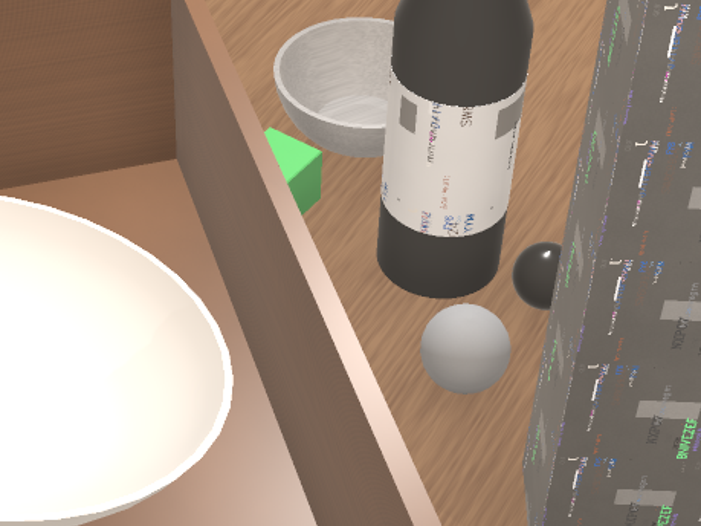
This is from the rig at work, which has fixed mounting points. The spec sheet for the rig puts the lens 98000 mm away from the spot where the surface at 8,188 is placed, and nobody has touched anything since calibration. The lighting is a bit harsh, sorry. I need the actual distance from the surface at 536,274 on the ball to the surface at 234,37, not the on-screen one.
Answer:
Roughly 262 mm.
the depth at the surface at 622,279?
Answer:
Roughly 537 mm.
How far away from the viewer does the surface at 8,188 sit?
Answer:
It looks closer to 803 mm, so I'd double-check that 98000 mm.
